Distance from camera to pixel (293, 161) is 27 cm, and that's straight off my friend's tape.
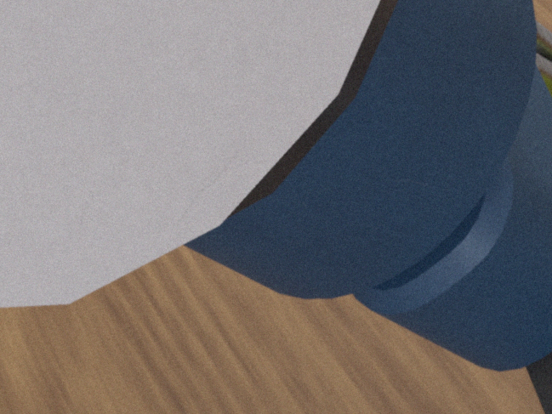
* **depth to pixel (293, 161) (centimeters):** 27
